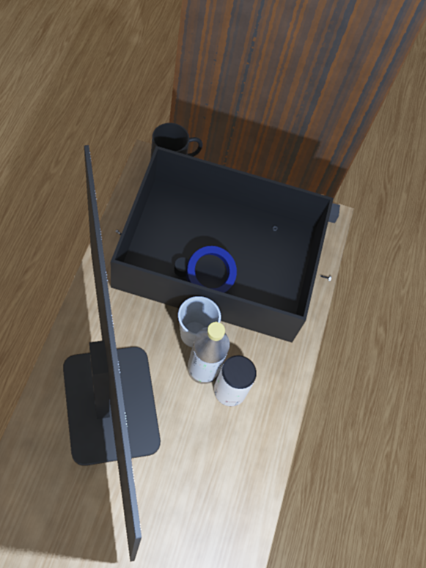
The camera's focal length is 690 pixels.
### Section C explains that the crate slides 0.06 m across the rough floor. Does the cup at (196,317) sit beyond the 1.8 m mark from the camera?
no

